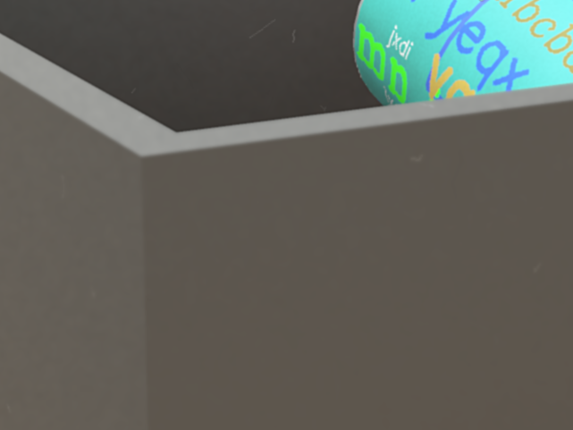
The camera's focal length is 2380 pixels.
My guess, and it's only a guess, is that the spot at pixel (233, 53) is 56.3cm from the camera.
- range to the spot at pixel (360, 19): 60.6cm
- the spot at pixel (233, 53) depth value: 69.7cm
